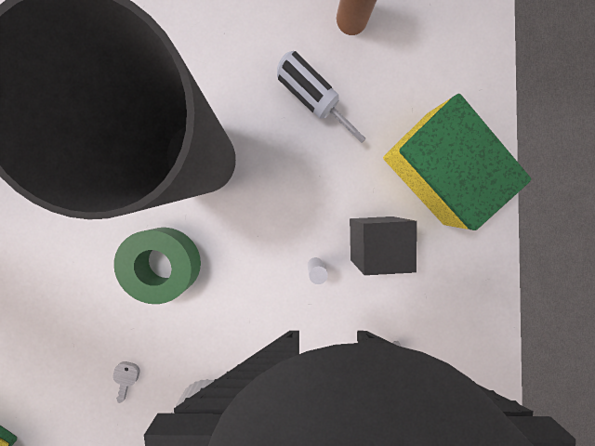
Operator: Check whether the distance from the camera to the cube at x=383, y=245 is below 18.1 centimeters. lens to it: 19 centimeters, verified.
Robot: No
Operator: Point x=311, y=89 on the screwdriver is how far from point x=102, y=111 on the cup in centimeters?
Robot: 16.2 centimeters
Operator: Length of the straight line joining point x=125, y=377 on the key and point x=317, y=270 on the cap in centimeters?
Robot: 26 centimeters
